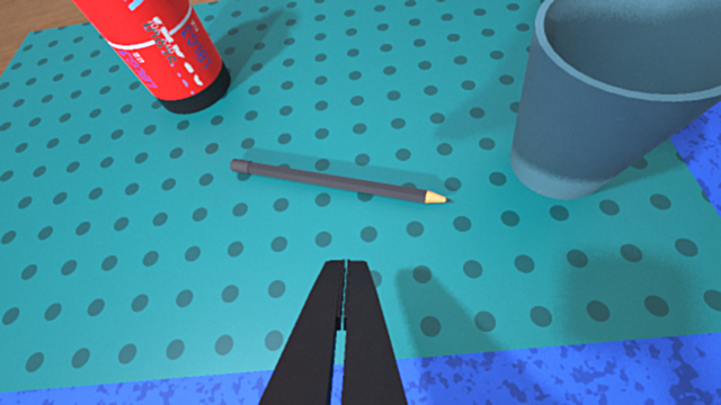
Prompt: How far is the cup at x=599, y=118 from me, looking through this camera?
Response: 12.6 centimetres.

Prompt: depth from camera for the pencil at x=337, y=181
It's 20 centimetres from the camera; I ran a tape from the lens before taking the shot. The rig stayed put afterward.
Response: 20 centimetres from the camera.

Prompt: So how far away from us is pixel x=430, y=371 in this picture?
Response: The depth is 15.5 centimetres.

